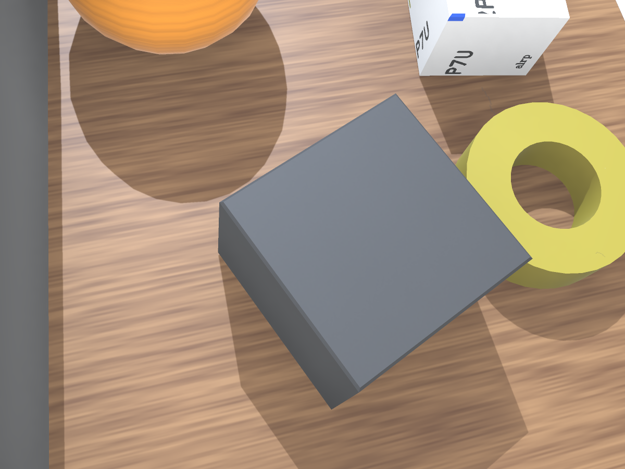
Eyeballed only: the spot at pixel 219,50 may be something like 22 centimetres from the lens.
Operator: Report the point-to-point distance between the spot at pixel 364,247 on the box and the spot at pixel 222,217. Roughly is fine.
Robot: Close to 4 centimetres.
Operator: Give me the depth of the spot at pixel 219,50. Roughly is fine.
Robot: Estimated at 26 centimetres.
